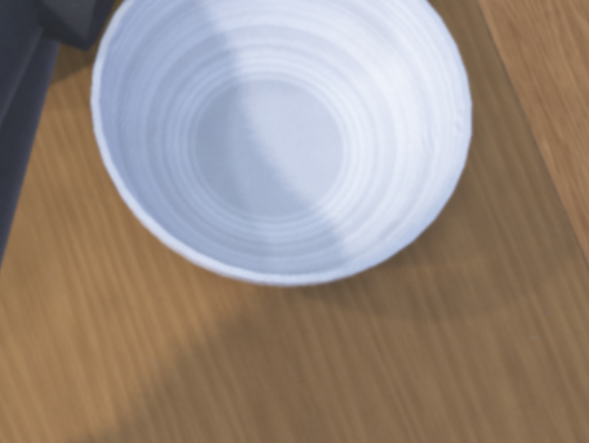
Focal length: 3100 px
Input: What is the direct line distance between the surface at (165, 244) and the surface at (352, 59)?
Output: Approximately 12.5 centimeters.
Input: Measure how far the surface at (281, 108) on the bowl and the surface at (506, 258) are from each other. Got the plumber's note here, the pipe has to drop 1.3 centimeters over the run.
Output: Close to 10.8 centimeters.
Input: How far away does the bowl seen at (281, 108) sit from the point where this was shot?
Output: About 124.7 centimeters.
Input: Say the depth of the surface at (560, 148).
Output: I'd estimate 220.5 centimeters.
